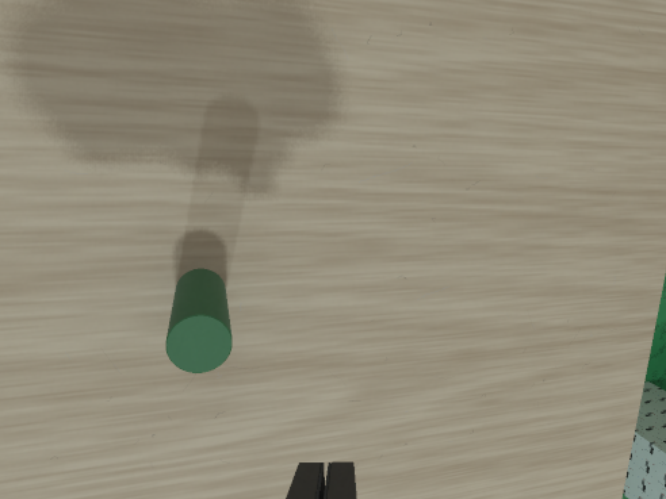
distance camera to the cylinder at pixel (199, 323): 8.4 inches.
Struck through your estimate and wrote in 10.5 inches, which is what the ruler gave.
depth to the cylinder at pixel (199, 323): 10.5 inches.
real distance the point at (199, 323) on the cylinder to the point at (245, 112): 5.9 inches.
